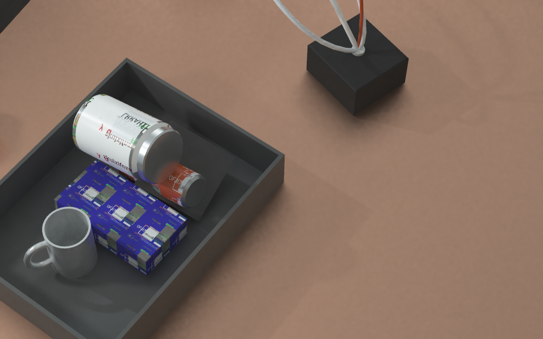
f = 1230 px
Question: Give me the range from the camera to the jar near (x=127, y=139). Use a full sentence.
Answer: The z-distance from the camera to the jar near (x=127, y=139) is 1.71m.

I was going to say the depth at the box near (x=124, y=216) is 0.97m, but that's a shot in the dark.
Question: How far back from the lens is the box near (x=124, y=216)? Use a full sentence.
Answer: The camera is separated from the box near (x=124, y=216) by 1.76m.

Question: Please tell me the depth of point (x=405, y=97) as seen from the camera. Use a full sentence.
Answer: Along the camera's viewing axis, point (x=405, y=97) is 1.94m out.

